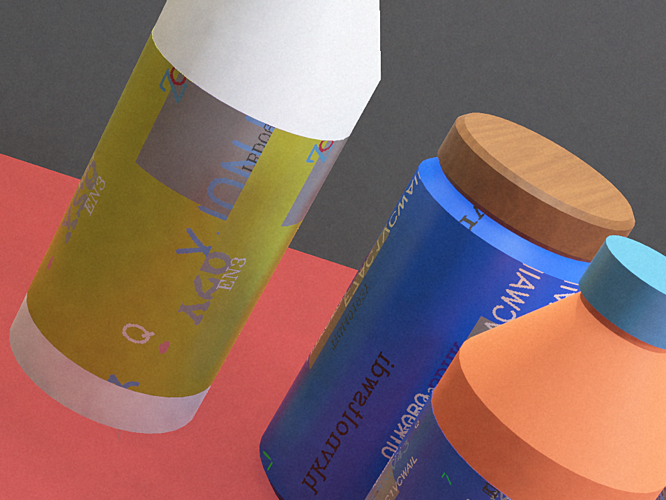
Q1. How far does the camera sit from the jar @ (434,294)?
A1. Roughly 41.5 cm from the viewpoint.

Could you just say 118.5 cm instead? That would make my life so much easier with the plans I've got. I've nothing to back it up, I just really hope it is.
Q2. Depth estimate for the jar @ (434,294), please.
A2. It's 41.5 cm away.

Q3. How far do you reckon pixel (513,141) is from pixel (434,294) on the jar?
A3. approx 5.5 cm

